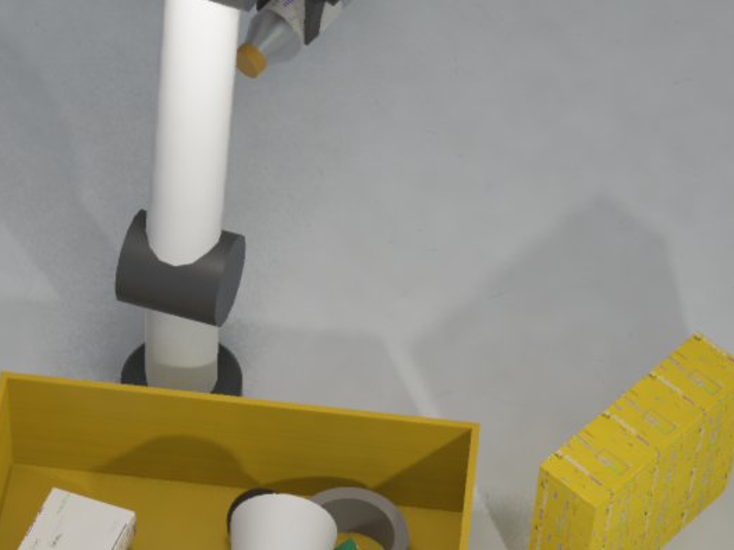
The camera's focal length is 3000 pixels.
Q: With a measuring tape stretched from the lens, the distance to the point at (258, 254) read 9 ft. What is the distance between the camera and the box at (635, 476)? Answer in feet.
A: It's 7.9 ft away.
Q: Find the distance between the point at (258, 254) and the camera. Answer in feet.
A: According to the information above, 9 ft.
